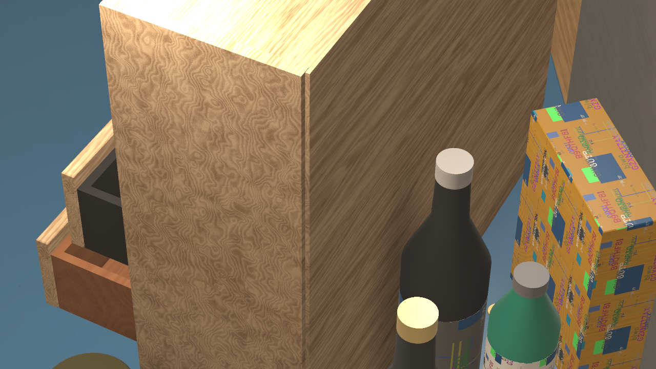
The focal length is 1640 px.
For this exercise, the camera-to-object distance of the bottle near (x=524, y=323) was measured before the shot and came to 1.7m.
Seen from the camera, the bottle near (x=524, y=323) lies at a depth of 1.7m.
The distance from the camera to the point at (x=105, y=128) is 1.66m.
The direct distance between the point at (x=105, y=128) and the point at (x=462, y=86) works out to 0.38m.
